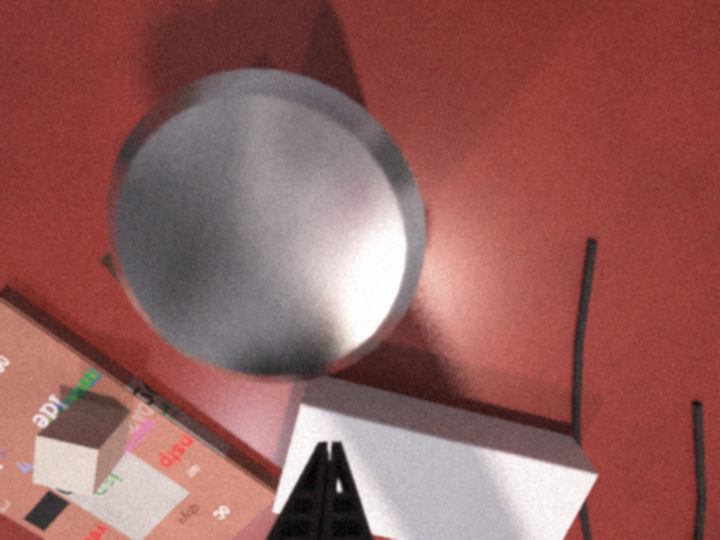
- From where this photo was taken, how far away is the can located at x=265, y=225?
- about 0.063 m
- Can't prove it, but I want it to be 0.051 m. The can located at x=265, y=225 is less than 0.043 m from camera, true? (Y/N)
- N
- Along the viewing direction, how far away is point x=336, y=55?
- about 0.177 m
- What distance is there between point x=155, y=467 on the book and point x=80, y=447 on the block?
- about 0.05 m
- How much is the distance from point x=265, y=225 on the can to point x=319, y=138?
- about 0.016 m
